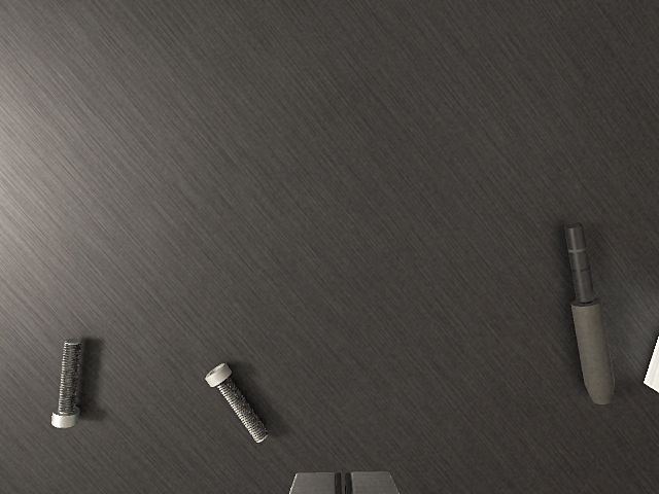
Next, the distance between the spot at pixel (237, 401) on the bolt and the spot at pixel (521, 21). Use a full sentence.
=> The segment joining the spot at pixel (237, 401) on the bolt and the spot at pixel (521, 21) has a length of 0.173 m.
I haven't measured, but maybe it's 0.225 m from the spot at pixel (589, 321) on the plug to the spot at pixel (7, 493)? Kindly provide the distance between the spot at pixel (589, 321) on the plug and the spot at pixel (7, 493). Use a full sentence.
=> The vector from the spot at pixel (589, 321) on the plug to the spot at pixel (7, 493) has a length of 0.232 m.
